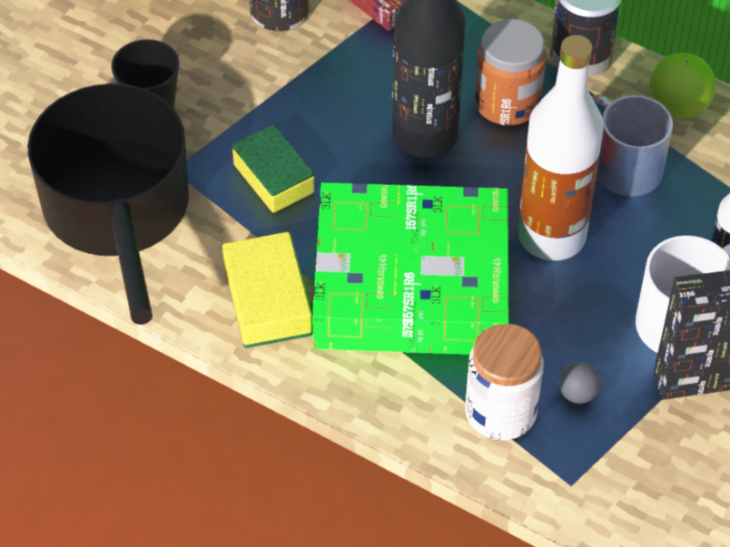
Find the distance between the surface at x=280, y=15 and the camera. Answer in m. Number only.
2.34
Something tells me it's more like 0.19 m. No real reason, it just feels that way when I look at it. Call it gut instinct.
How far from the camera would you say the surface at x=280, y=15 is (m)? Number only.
2.34
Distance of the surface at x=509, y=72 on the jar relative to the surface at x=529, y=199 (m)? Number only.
0.18
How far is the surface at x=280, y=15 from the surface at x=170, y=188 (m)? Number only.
0.32
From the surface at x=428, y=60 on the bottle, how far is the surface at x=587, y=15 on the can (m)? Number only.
0.23
